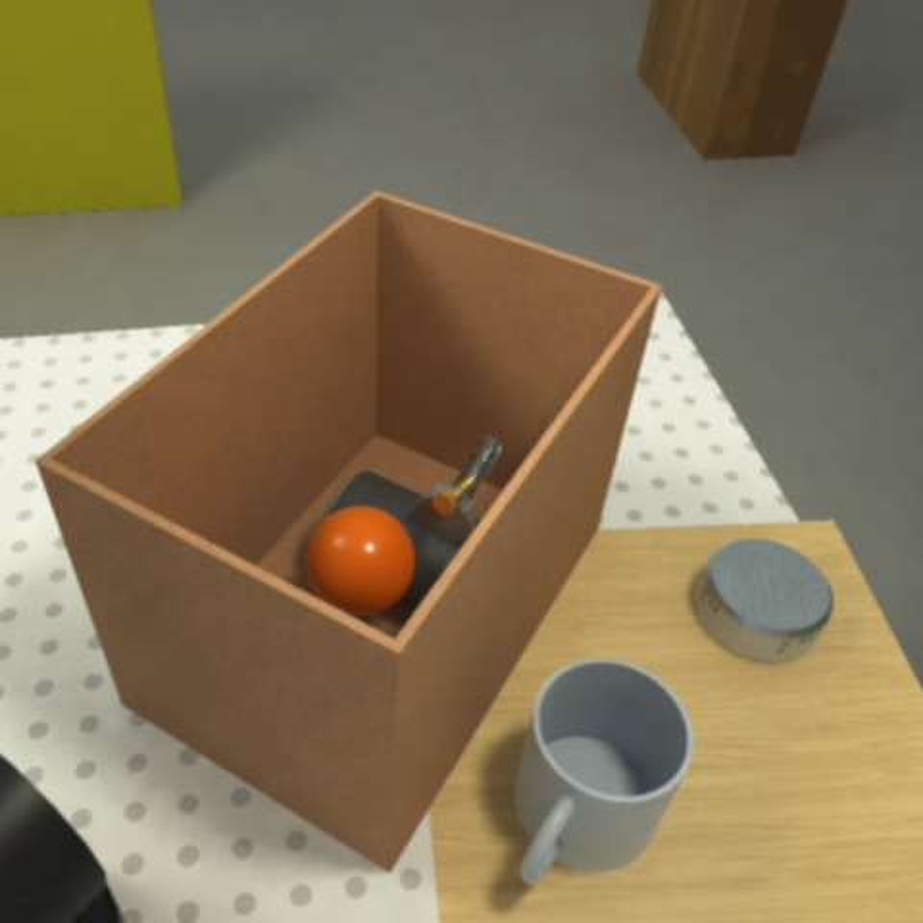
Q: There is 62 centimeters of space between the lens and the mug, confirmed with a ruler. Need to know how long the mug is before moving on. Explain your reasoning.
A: Distance = 62.0 cm (your figure)
Opposite edges: (579, 868), (629, 664)
Size in the image = √((629 − 579)² + (868 − 664)²) = 210 px
Focal length ≈ 940 px
True size = distance × size in the image / focal length = 62.0 × 210 / 940 = 13.9 cm
